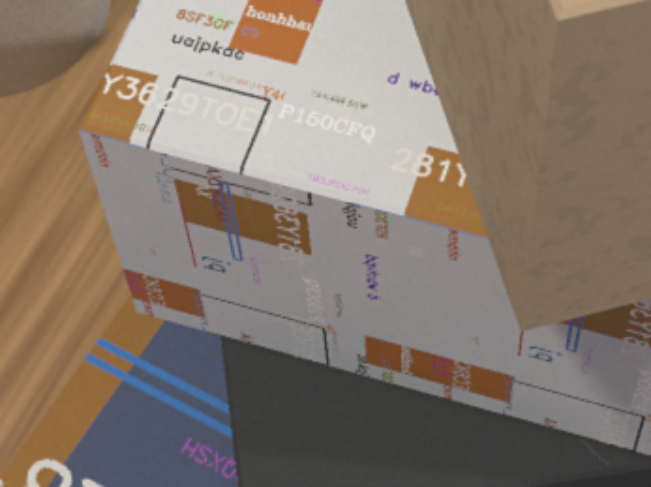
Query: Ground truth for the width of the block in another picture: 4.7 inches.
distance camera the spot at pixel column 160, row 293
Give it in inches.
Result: 11.5 inches
